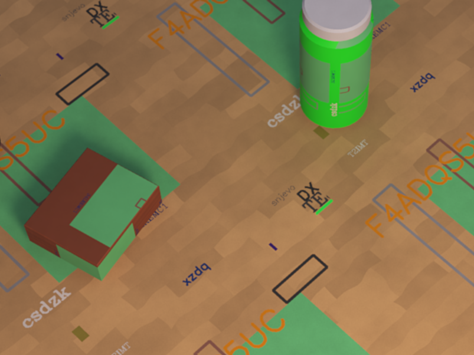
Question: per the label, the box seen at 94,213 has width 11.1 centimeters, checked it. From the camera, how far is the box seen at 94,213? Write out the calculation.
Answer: Actual size = 11.1 cm (given)
Edge pixels: (57, 184), (131, 241)
Size in pixels = √((131 - 57)² + (241 - 184)²) = 93 px
Focal length ≈ 1330 px
Distance from the camera = focal length · actual size / size in pixels = 1330 · 11.1 / 93 = 158.7 cm
